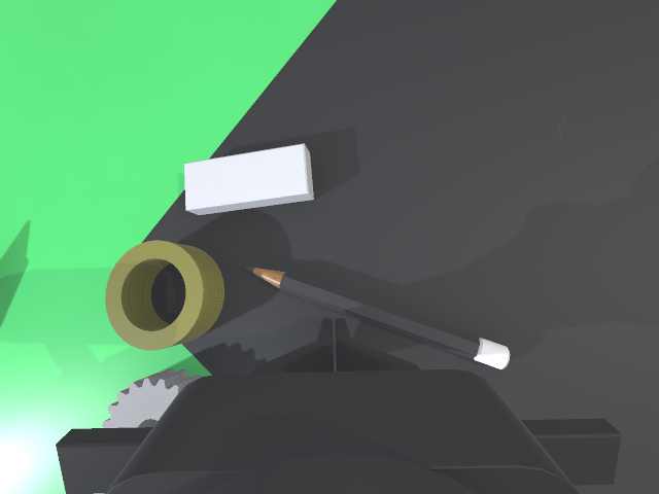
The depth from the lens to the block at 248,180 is 5.8 in.
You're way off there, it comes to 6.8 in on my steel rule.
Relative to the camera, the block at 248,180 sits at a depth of 6.8 in.
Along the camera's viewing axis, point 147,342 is 6.4 in out.
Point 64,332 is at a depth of 7.9 in.
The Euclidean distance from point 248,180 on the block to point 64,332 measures 6 in.
